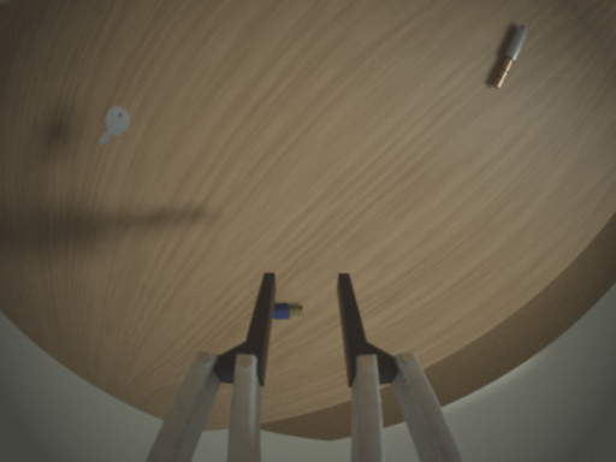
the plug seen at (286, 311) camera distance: 9.9 inches
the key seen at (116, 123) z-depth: 6 inches
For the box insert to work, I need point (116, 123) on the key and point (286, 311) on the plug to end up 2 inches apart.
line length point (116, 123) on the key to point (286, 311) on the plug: 9.4 inches
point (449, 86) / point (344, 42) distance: 3.2 inches
